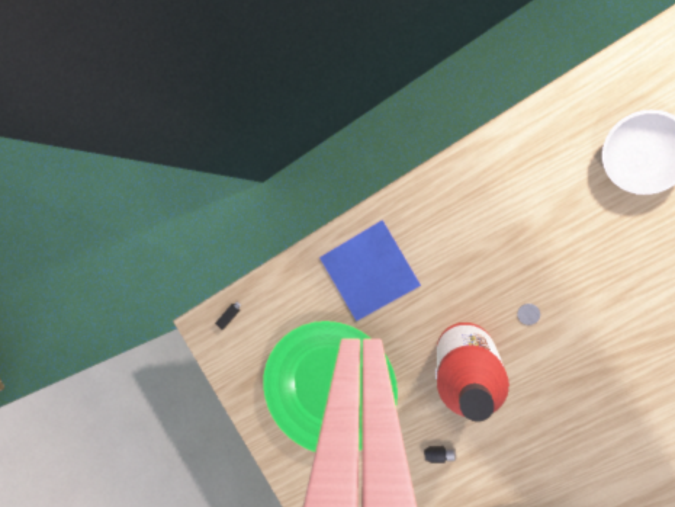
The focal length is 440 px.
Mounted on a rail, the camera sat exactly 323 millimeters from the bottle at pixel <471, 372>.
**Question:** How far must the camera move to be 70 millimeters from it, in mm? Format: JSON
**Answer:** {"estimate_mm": 253}

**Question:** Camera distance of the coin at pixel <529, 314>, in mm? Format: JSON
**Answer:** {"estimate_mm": 408}

